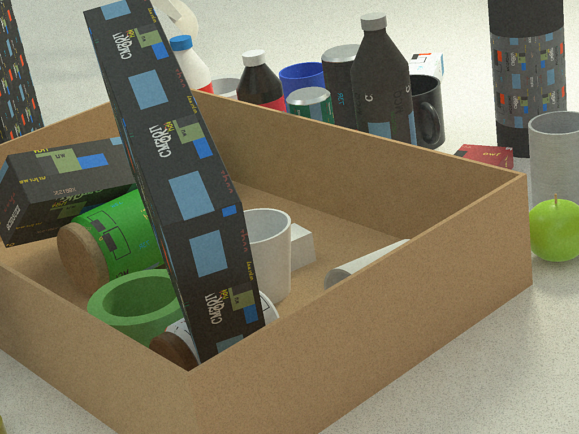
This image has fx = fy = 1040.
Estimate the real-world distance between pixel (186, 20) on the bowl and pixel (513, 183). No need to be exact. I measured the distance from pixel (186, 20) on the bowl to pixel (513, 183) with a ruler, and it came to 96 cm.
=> The stated value is 96 cm.
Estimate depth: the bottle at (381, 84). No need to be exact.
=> The camera is 121 cm from the bottle at (381, 84).
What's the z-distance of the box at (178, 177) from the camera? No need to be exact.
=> Depth: 77 cm.
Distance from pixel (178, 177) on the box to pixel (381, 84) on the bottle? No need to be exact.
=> Straight line: 49 cm.
